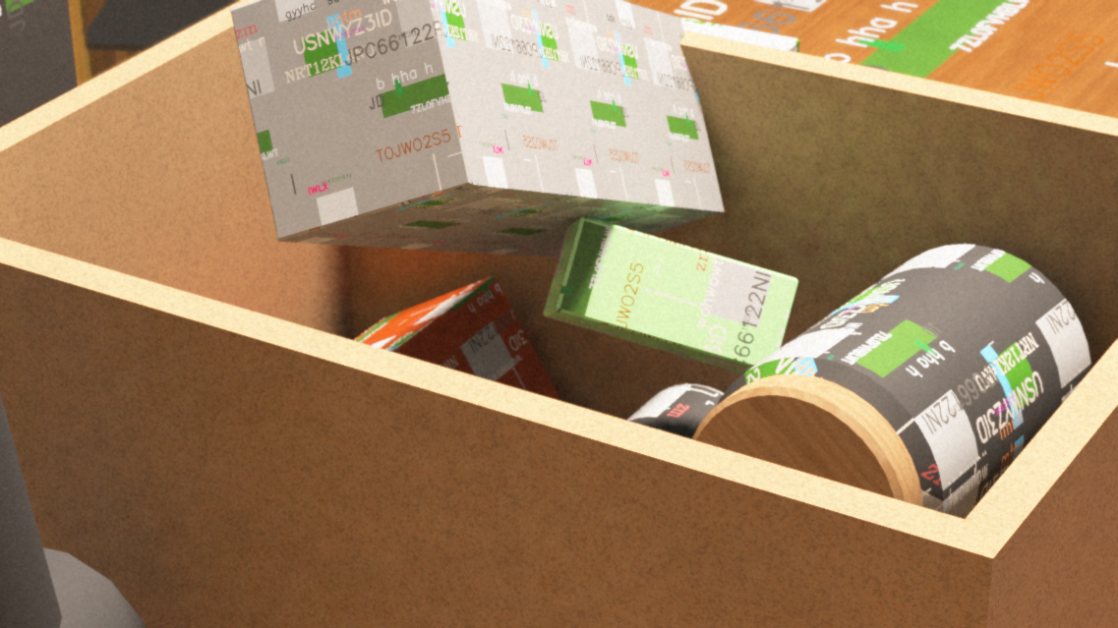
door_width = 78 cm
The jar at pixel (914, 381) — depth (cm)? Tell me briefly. It's about 75.8 cm away.
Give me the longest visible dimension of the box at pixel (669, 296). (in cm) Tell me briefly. It's about 7.6 cm long.
